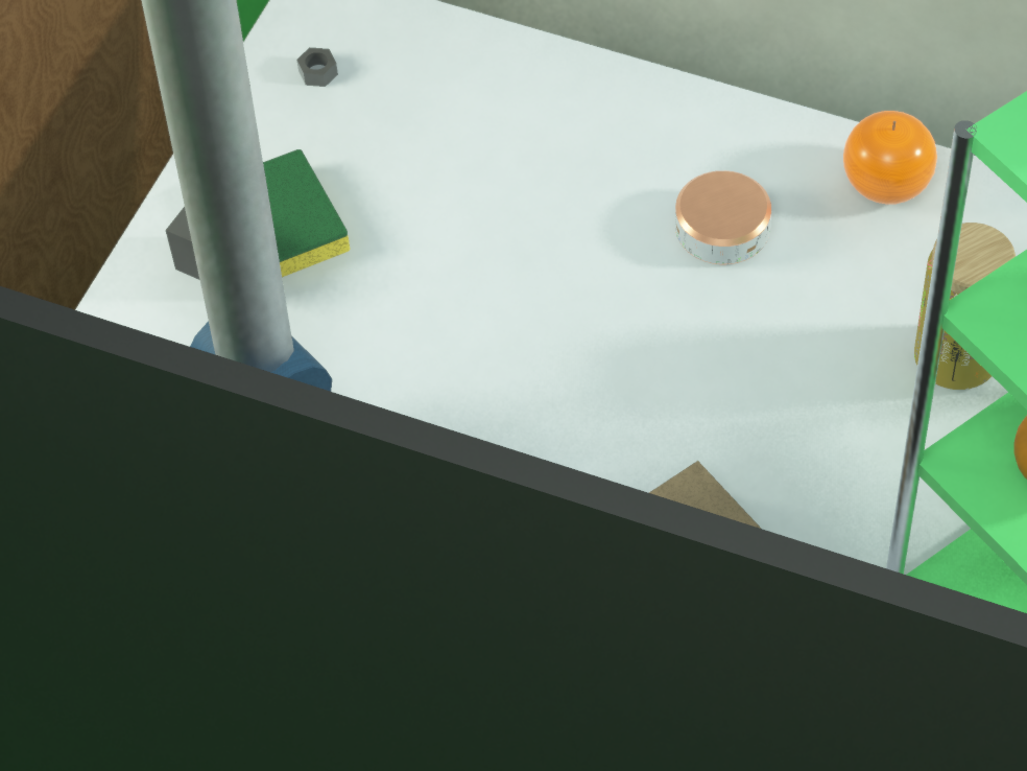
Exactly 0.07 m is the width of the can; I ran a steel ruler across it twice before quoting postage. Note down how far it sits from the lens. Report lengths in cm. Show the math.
True size ≈ 7.0 cm (given)
Opposite edges: (675, 217), (770, 217)
Apparent size = 770 − 675 = 95 px
Focal length ≈ 2520 px
Depth = focal length × true size ÷ apparent size = 2520 × 7.0 ÷ 95 = 185.7 cm
